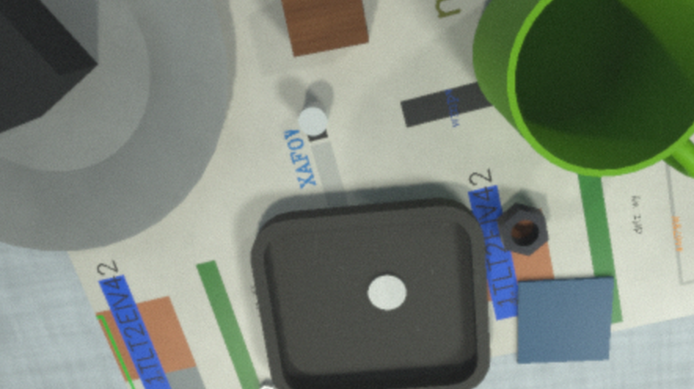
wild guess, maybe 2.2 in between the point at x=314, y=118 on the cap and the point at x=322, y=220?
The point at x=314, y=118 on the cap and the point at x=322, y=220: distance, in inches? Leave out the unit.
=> 2.3
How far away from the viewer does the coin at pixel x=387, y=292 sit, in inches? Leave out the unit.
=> 15.7
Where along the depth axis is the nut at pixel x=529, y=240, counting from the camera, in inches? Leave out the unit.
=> 15
